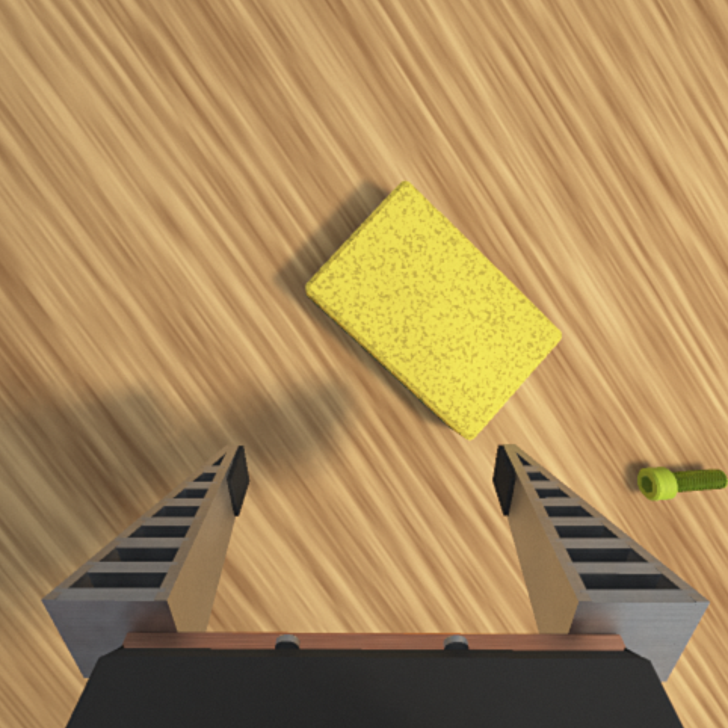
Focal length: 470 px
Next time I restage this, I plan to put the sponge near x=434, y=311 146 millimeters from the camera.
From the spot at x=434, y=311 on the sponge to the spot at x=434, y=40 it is 131 millimeters.
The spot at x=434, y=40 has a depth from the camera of 213 millimeters.
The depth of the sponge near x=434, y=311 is 197 millimeters.
